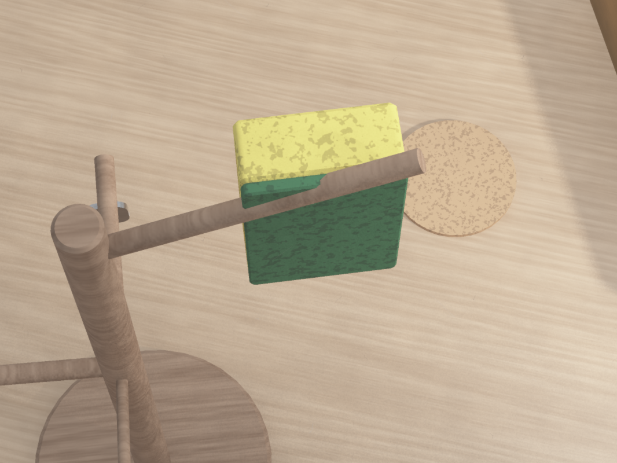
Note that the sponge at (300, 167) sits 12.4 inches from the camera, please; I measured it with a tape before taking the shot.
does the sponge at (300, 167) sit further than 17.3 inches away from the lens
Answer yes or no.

no

